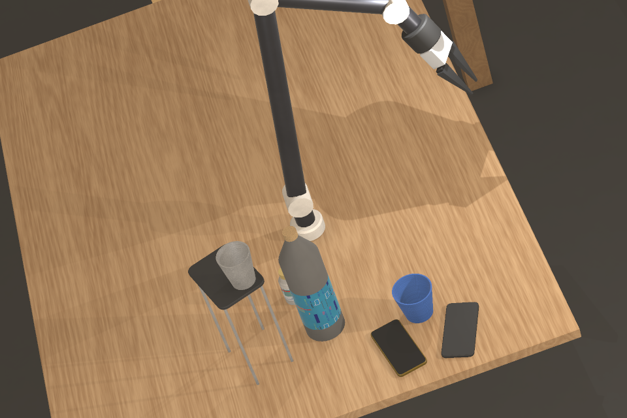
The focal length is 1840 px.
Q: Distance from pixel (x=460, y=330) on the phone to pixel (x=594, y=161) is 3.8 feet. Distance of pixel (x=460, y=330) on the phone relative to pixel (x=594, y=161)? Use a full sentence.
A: The vector from pixel (x=460, y=330) on the phone to pixel (x=594, y=161) has a length of 3.8 feet.
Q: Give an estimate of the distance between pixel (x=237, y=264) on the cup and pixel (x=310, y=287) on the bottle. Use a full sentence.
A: Going straight from pixel (x=237, y=264) on the cup to pixel (x=310, y=287) on the bottle covers 0.5 feet.
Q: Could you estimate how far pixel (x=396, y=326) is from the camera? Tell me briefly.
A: The z-distance from the camera to pixel (x=396, y=326) is 10.5 feet.
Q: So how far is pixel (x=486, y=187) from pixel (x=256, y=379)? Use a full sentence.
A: Taking depth into account, pixel (x=486, y=187) and pixel (x=256, y=379) are 1.9 feet apart.
